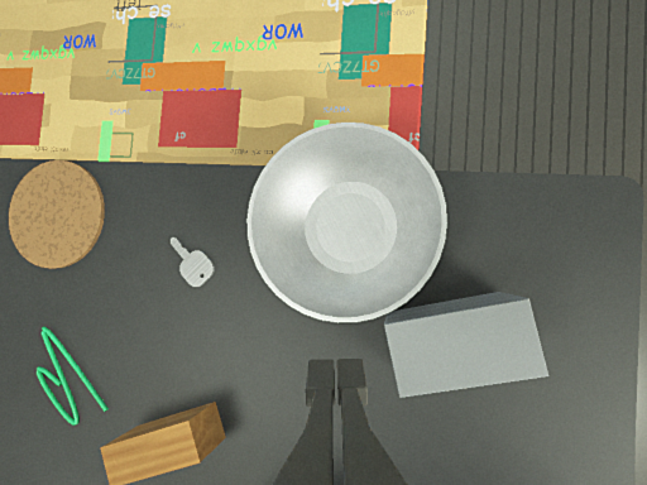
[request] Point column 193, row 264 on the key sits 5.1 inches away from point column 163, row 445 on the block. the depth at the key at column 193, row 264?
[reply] 12.3 inches
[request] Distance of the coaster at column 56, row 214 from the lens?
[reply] 13.3 inches
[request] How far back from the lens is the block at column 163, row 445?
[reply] 10.5 inches
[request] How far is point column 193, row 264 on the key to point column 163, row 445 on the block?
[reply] 5.1 inches
